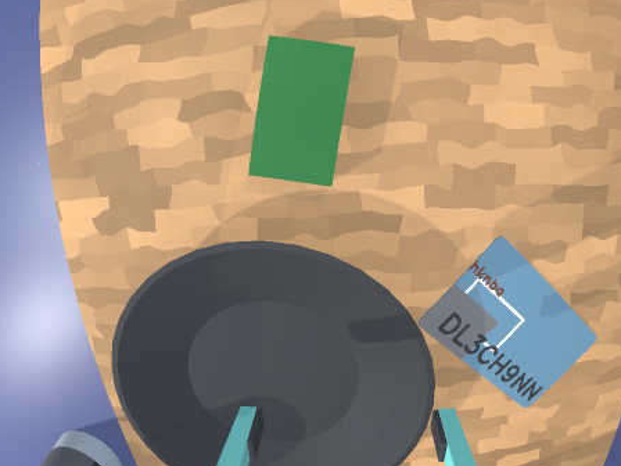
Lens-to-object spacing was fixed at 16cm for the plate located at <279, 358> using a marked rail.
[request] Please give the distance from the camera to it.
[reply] 16cm.
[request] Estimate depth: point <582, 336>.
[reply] That's 16cm.
